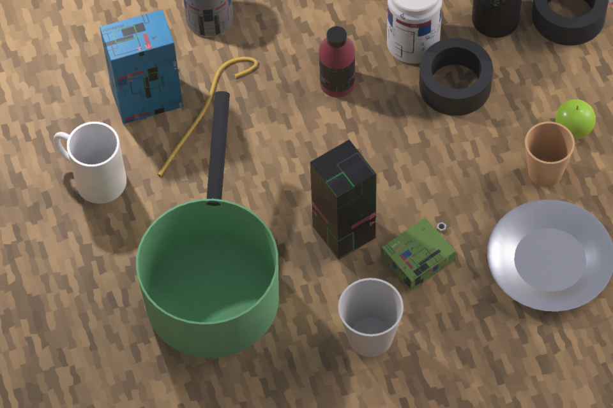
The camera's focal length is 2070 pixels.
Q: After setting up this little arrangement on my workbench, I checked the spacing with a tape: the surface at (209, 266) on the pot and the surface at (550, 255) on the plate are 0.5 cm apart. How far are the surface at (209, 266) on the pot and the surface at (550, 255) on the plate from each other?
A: That 0.5 cm doesn't fit this picture. I'd estimate 0.5 m.
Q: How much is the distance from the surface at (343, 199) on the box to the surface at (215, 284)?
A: about 0.25 m
